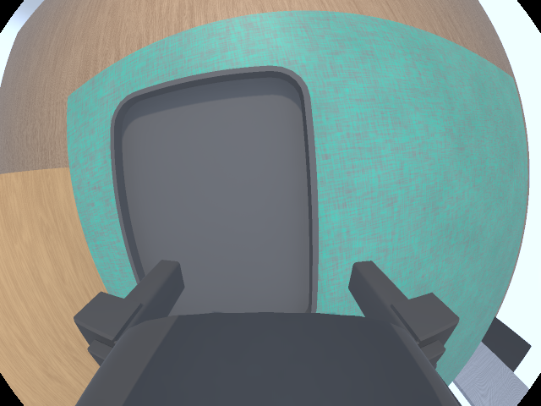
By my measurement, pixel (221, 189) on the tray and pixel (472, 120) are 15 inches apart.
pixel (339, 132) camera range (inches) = 7
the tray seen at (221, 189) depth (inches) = 7
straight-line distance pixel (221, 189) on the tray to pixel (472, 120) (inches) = 15
